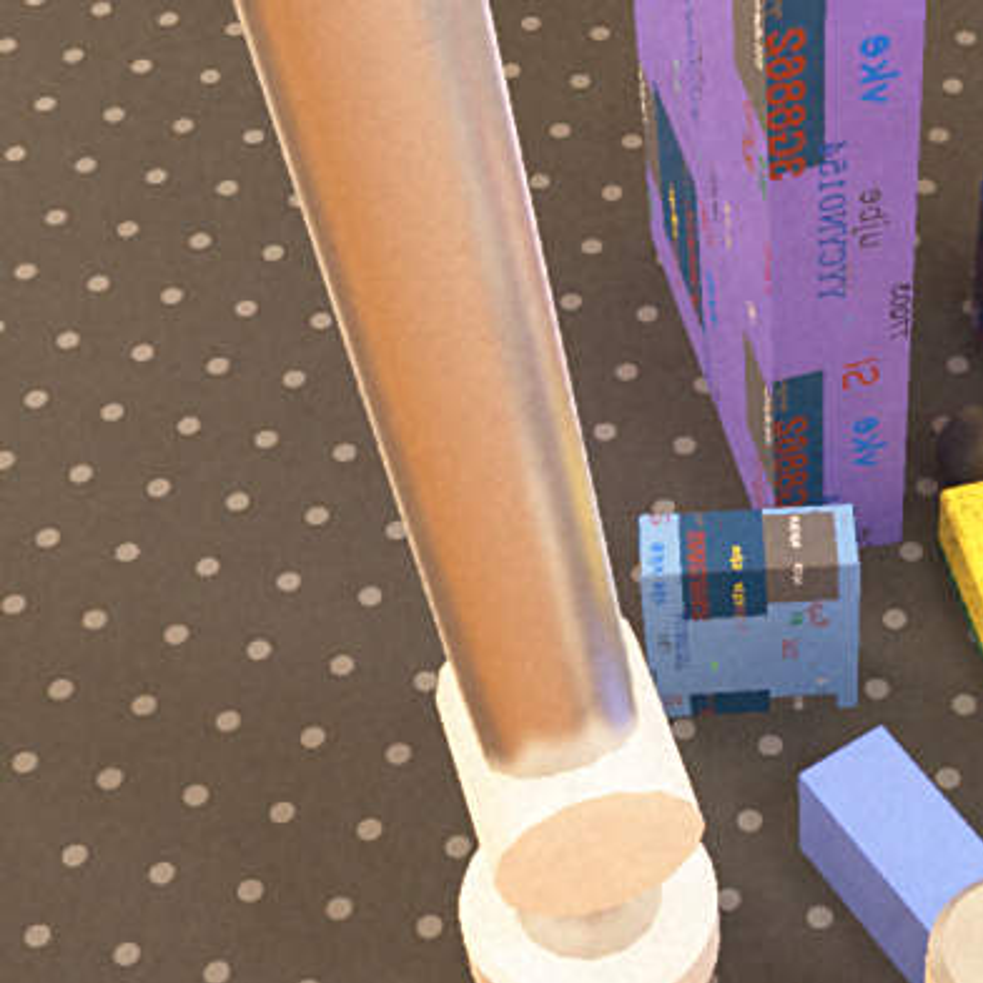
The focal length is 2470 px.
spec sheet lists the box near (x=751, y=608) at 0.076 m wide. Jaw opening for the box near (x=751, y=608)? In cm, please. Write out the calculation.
Real size = 7.6 cm (as stated)
There's nothing to calculate: the width is 7.6 cm.
